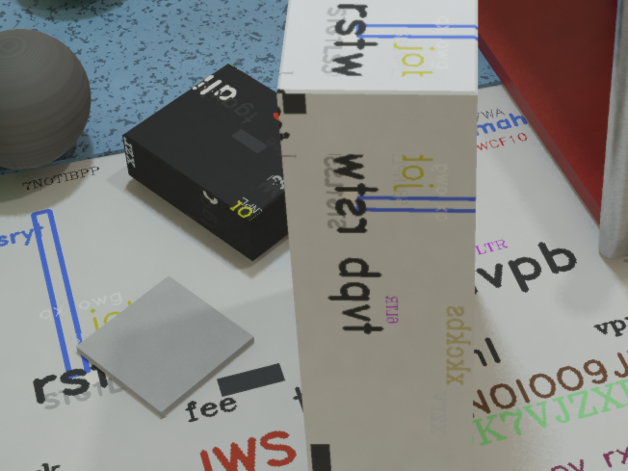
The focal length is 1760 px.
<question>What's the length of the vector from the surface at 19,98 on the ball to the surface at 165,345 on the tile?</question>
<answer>13.5 centimeters.</answer>
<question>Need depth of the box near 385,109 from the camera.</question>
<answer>48.1 centimeters.</answer>
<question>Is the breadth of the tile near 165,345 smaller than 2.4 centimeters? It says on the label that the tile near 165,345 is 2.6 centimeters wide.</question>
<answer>Nope.</answer>
